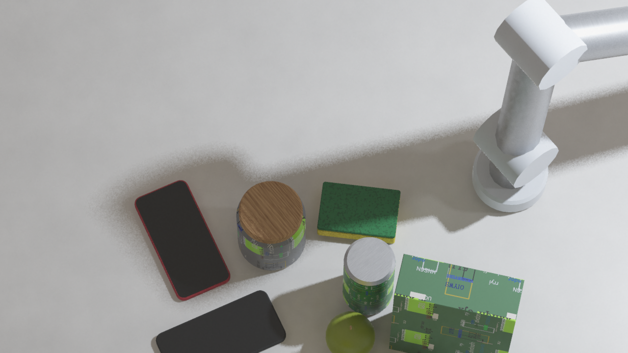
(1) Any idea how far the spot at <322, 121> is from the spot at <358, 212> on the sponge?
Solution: 15 cm
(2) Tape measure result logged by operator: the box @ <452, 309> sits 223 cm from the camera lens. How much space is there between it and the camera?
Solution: 223 cm
